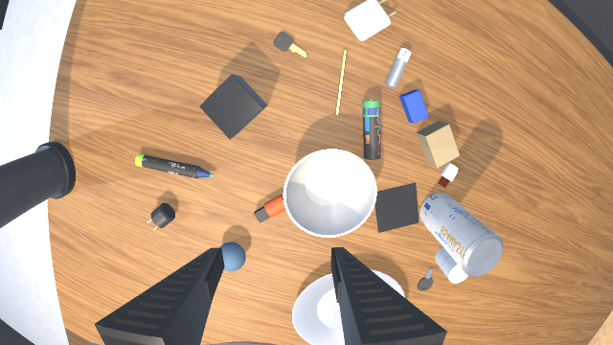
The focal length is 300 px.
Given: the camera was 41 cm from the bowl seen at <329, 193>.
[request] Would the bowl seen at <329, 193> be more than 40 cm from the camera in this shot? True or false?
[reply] True
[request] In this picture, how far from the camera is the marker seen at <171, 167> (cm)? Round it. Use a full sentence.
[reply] The z-distance from the camera to the marker seen at <171, 167> is 38 cm.
